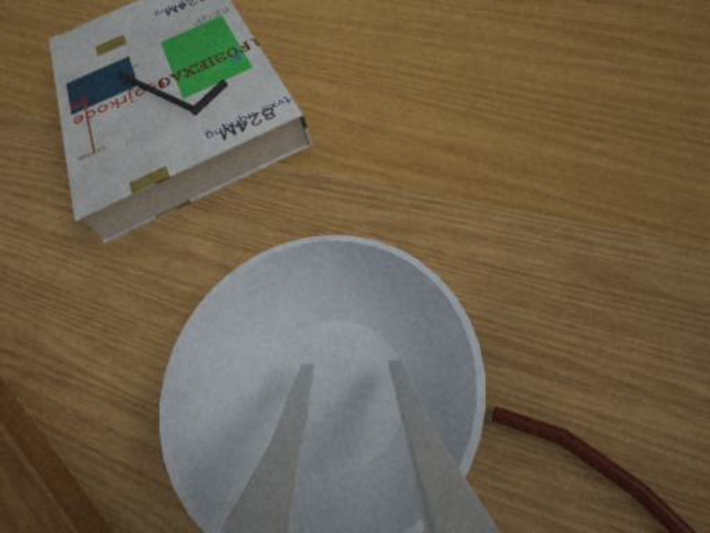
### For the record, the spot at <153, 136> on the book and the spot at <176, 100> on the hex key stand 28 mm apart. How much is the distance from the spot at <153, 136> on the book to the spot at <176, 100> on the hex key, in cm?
2.8

